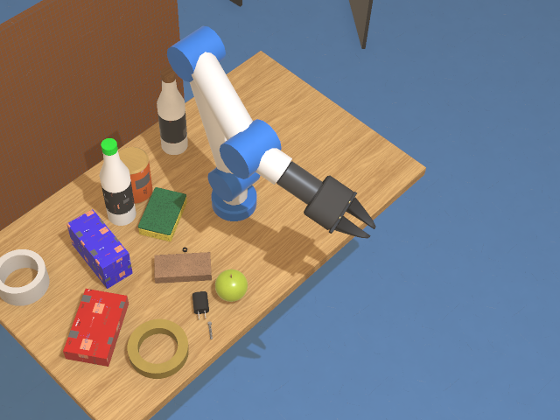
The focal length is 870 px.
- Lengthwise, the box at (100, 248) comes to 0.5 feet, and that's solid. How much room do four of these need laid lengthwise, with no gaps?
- That would be 2 feet.
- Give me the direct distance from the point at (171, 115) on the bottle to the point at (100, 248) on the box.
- I get 1.1 feet.
